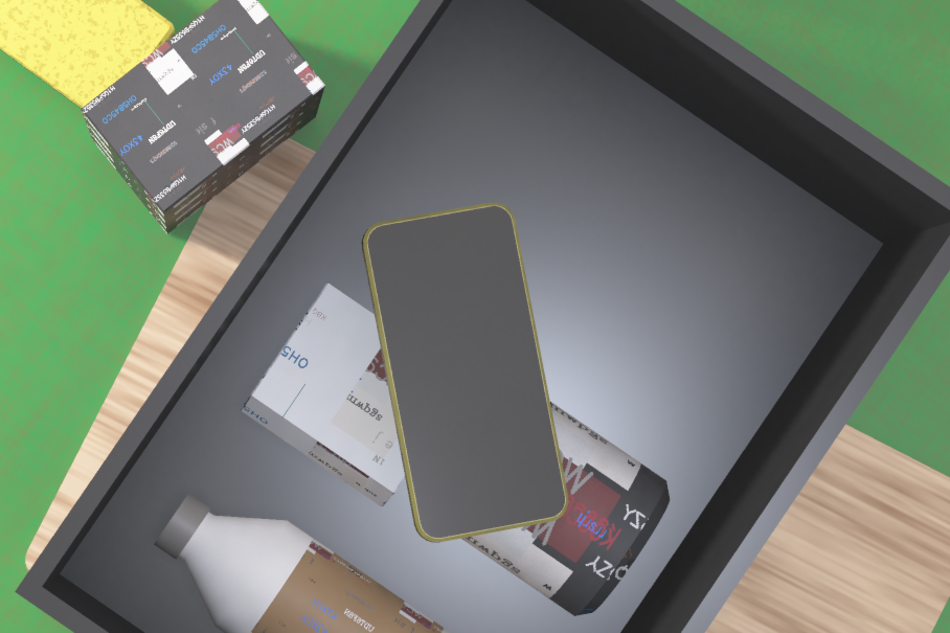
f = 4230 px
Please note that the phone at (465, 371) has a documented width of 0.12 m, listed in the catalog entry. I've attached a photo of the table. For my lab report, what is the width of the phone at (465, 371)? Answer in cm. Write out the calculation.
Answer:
Real span: about 12.0 cm (from the question)
No estimate is needed, so the answer is 12.0 cm.
